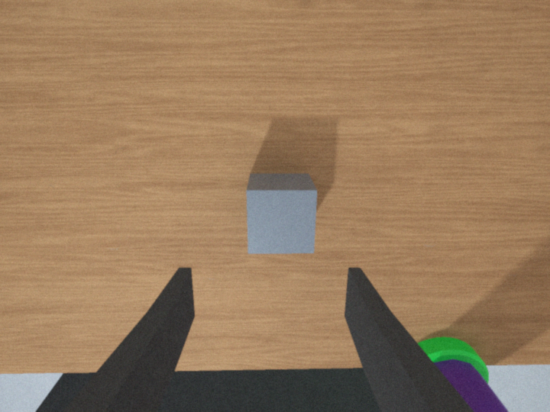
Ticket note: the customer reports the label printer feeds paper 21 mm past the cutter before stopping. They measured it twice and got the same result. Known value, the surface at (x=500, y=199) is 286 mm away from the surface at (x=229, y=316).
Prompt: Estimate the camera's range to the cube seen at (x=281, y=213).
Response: 244 mm

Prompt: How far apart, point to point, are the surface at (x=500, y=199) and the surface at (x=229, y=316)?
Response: 286 mm

